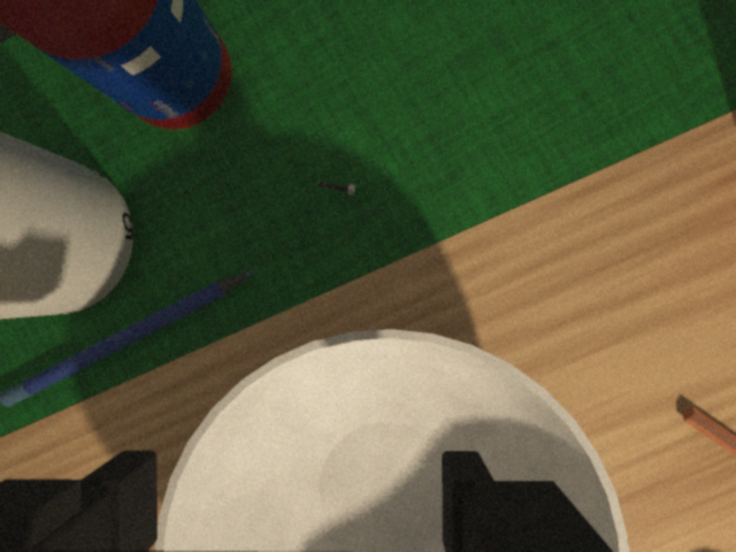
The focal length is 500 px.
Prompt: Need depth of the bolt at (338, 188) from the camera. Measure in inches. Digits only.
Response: 9.4

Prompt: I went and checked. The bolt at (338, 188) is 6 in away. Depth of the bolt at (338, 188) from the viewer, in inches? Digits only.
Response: 6

